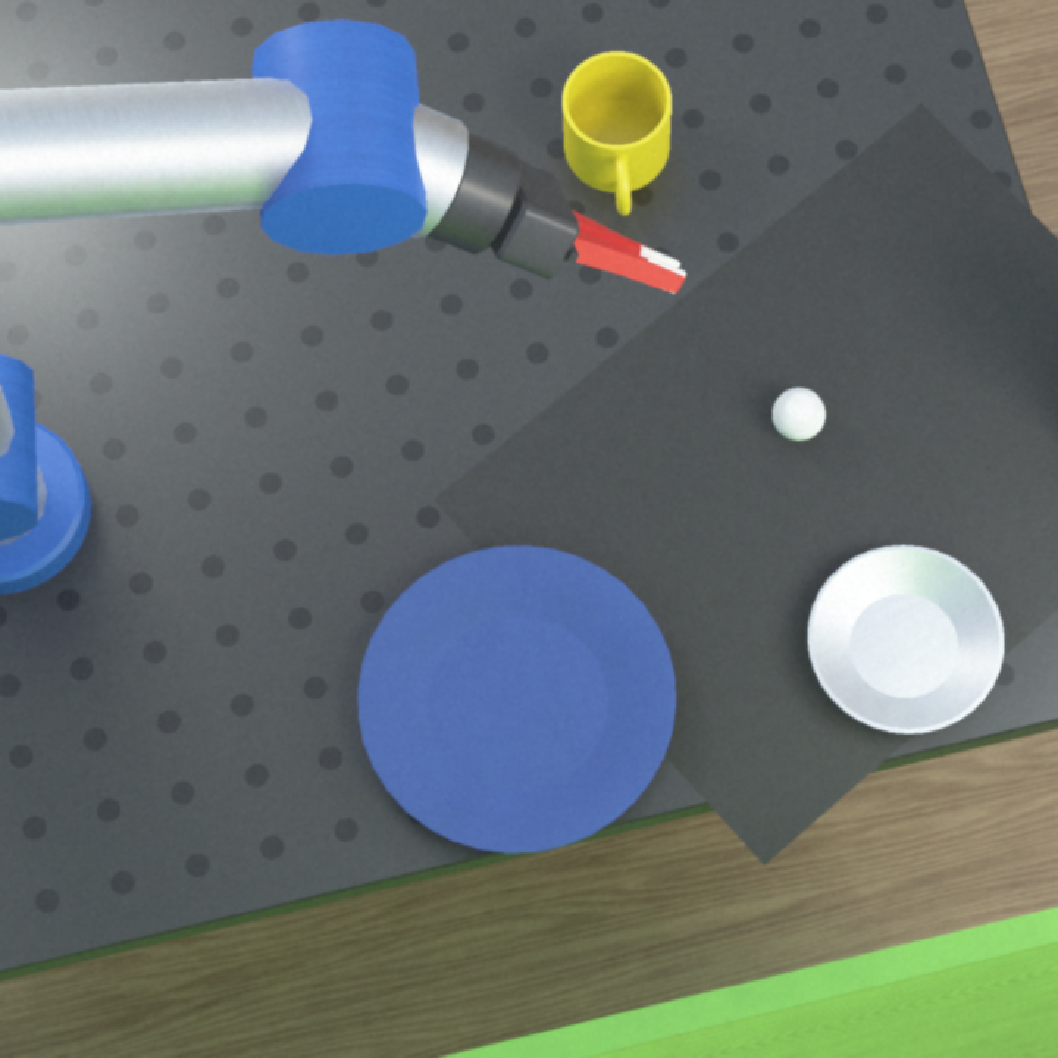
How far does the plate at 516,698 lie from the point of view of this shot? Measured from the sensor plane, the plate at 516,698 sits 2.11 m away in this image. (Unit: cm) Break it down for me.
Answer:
Distance ≈ 211.0 cm (given)
There's nothing to calculate: the depth is 211.0 cm.
